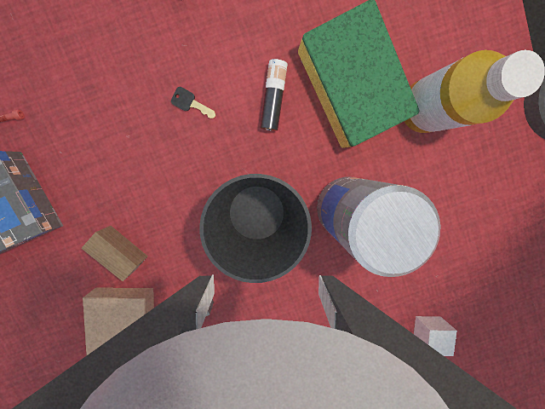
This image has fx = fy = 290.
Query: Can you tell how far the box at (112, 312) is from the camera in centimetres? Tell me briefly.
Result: Seen from the camera, the box at (112, 312) lies at a depth of 30.2 cm.
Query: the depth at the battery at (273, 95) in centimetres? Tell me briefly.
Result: Seen from the camera, the battery at (273, 95) lies at a depth of 28.5 cm.
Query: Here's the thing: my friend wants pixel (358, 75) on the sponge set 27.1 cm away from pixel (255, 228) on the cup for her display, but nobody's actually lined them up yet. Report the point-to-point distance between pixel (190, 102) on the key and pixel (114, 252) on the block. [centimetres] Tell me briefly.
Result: Pixel (190, 102) on the key and pixel (114, 252) on the block are 16.7 cm apart.
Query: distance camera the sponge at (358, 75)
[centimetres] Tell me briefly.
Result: The sponge at (358, 75) is at a depth of 26.7 cm.
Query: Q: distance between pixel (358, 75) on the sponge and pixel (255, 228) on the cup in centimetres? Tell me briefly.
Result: Going straight from pixel (358, 75) on the sponge to pixel (255, 228) on the cup covers 18 cm.
